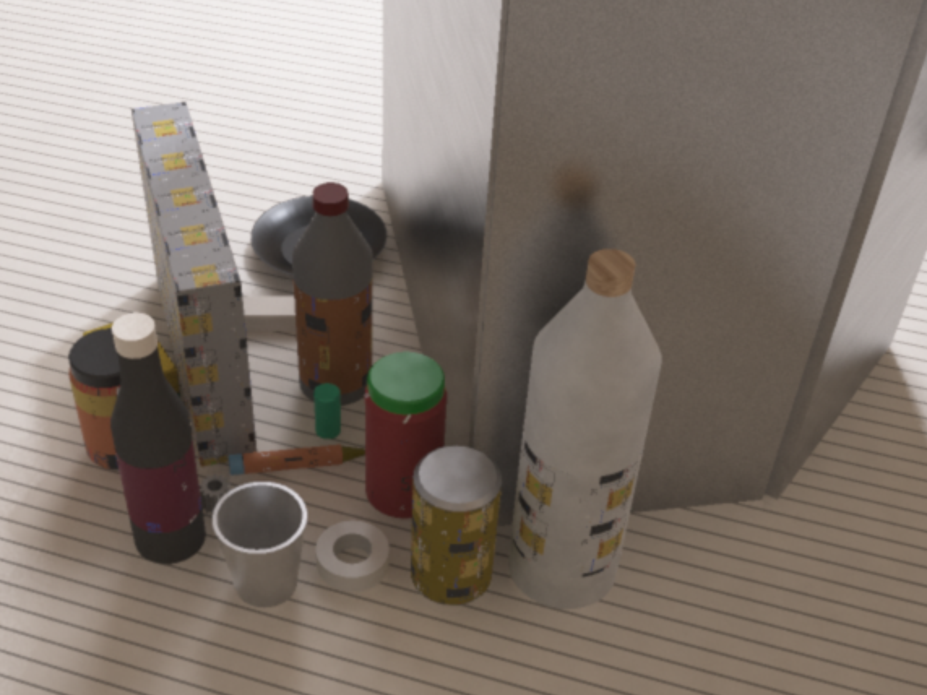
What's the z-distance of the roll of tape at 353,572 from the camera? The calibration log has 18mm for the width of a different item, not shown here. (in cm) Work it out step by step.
Actual span: about 5.8 cm
Edges: (317, 556), (388, 556)
Span in pixels = 388 - 317 = 71 px
Focal length: about 1310 px
Depth = focal length * actual span / span in pixels = 1310 * 5.8 / 71 = 107.0 cm
